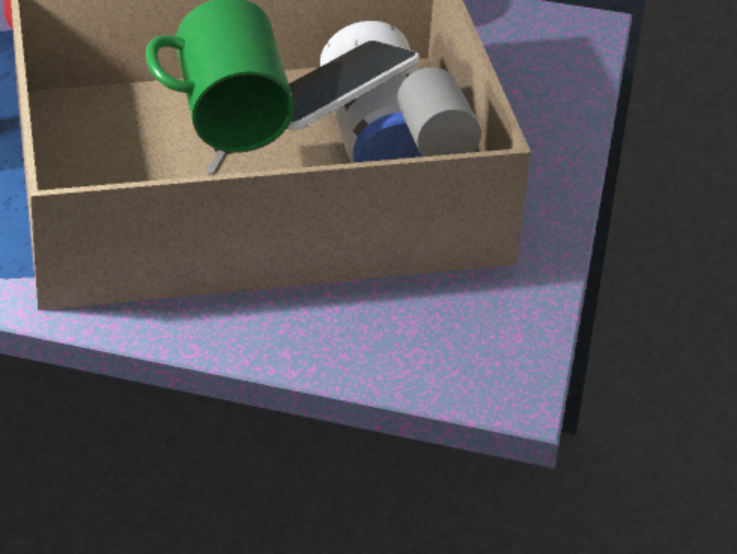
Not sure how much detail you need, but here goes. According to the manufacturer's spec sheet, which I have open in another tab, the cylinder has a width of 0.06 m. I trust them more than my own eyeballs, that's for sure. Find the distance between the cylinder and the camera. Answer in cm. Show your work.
Actual size ≈ 6.0 cm (given)
Endpoints: (410, 127), (467, 101)
Size in the image = √((467 - 410)² + (127 - 101)²) = 63 px
Focal length ≈ 1890 px
Depth = focal length × actual size / size in the image = 1890 × 6.0 / 63 = 180.0 cm
